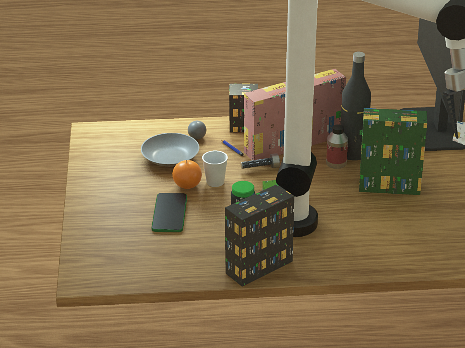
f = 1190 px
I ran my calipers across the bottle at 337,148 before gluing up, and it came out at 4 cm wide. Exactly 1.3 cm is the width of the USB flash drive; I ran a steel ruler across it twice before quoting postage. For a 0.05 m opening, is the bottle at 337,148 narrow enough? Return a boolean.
true
